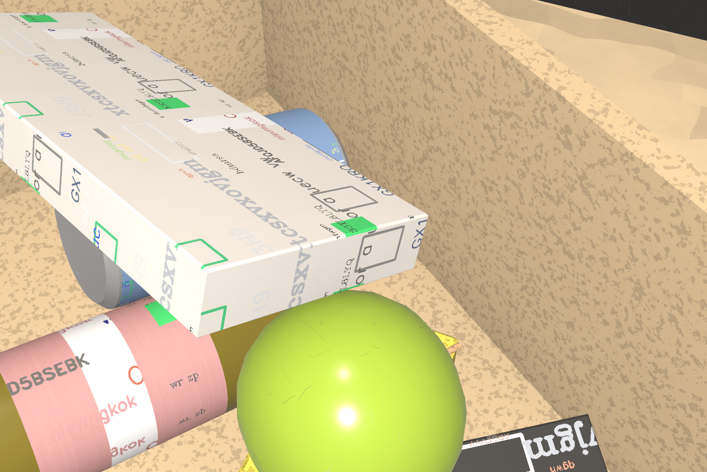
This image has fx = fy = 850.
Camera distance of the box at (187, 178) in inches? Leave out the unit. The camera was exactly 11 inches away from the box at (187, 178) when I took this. 11
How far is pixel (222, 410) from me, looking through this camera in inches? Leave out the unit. 14
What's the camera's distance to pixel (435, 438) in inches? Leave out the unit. 10
